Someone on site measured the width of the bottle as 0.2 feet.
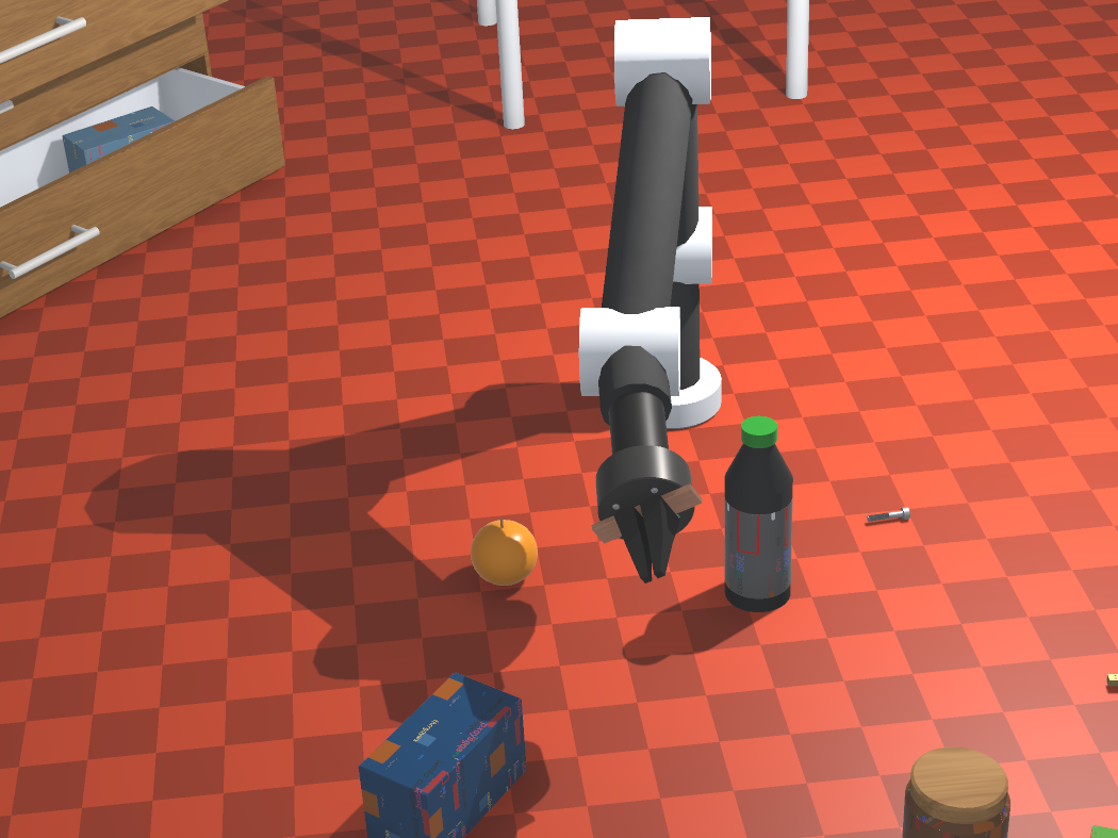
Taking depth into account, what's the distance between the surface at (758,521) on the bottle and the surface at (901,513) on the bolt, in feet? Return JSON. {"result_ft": 0.8}
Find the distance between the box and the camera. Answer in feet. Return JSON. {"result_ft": 5.3}
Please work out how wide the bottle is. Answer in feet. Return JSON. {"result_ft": 0.2}
